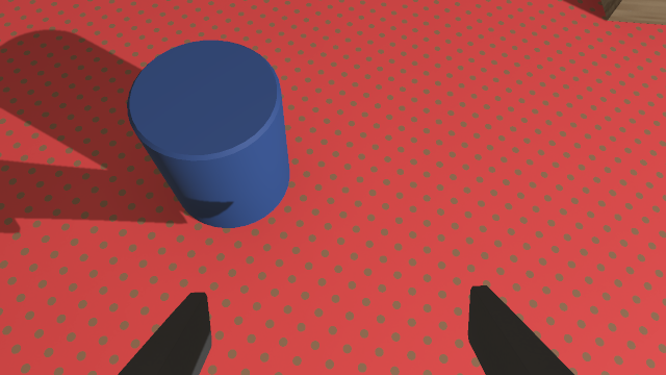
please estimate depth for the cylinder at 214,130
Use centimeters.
14.8 cm
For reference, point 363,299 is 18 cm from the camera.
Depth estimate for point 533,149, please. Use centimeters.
21.7 cm
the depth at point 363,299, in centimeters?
18 cm
